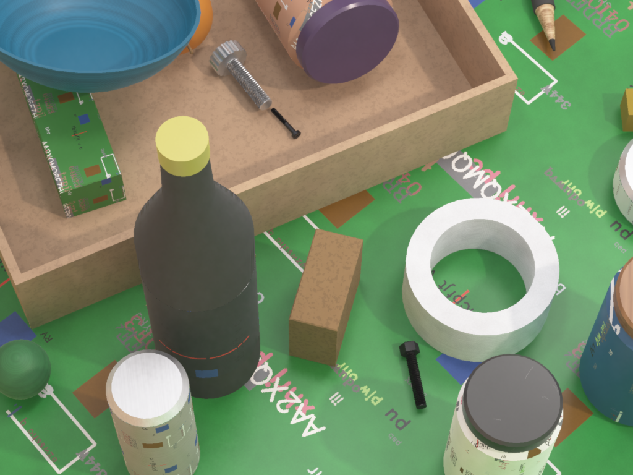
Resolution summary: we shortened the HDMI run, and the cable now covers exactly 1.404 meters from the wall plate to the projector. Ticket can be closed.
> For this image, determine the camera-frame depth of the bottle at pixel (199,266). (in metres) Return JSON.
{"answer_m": 0.971}
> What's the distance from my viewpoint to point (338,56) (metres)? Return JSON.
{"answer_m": 1.209}
